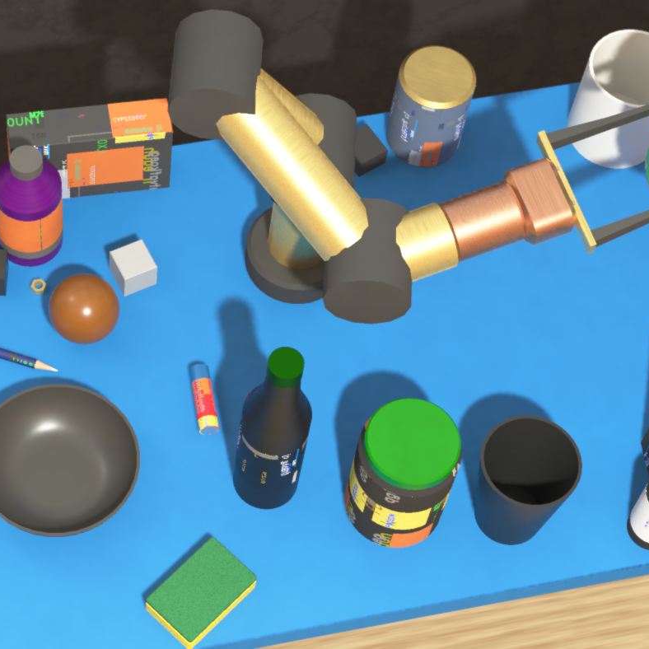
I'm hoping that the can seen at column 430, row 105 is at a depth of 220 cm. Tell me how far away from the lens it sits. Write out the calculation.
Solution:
Real size ~ 12.4 cm
Endpoints: (415, 165), (444, 47)
Size in the image = sqrt((444 - 415)**2 + (165 - 47)**2) = 122 px
Focal length ~ 2070 px
Distance = focal length * real size / size in the image = 2070 * 12.4 / 122 = 210.4 cm
